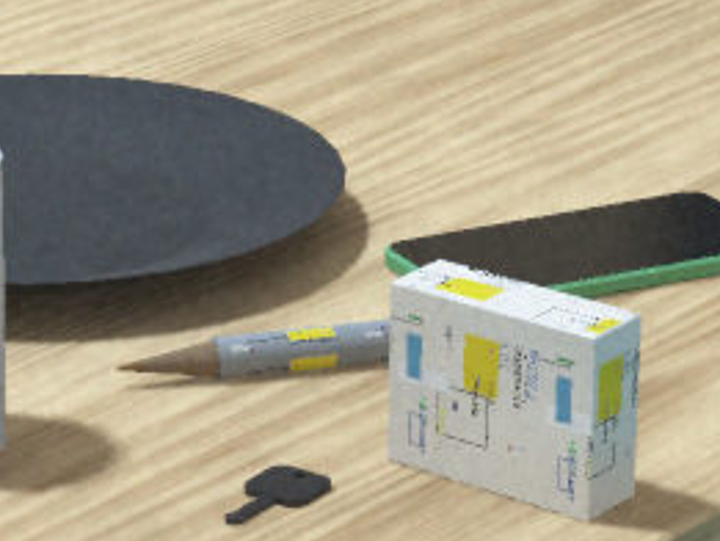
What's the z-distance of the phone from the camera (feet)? 5.3
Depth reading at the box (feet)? 4.6
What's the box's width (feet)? 0.3
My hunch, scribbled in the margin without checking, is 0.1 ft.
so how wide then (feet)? 0.3
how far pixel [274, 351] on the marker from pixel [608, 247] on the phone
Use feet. 0.6
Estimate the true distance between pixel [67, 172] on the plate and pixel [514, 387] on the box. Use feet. 1.2
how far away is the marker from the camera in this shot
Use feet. 4.9
